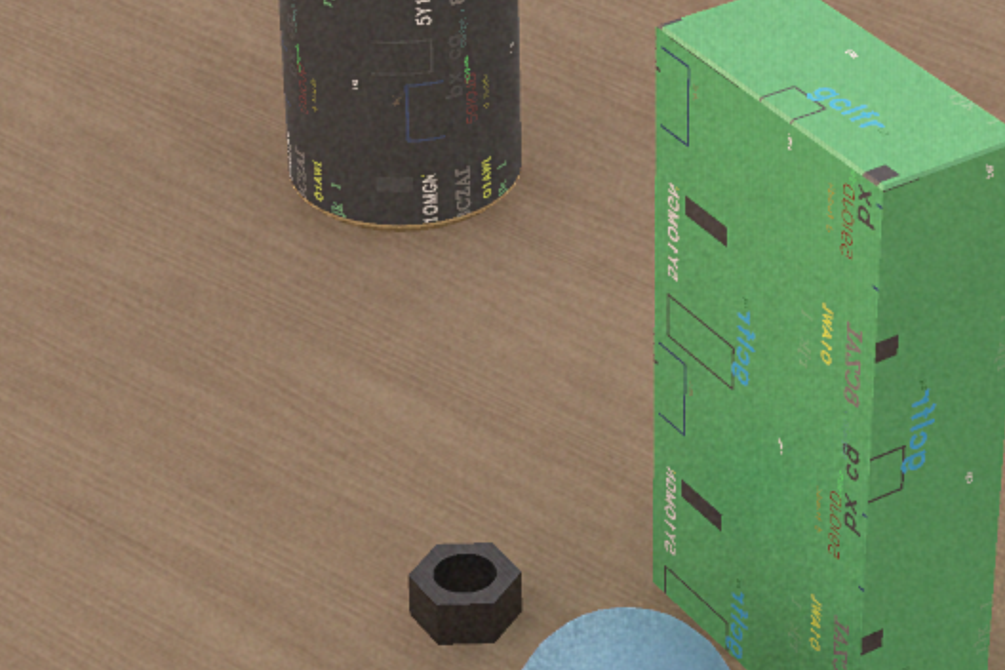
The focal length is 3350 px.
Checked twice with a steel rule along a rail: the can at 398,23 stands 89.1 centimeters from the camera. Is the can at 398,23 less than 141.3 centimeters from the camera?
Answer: yes
